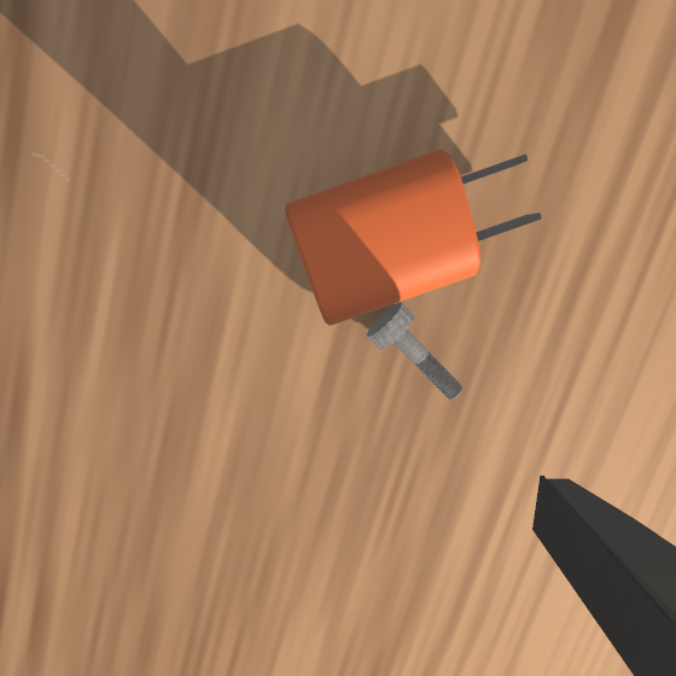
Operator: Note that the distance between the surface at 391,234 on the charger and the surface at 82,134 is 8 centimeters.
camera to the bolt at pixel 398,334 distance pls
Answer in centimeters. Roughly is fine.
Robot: 11 centimeters.
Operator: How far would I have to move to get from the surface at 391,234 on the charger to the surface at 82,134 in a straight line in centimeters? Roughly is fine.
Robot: 8 centimeters.
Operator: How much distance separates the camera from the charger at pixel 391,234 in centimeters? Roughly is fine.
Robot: 9 centimeters.
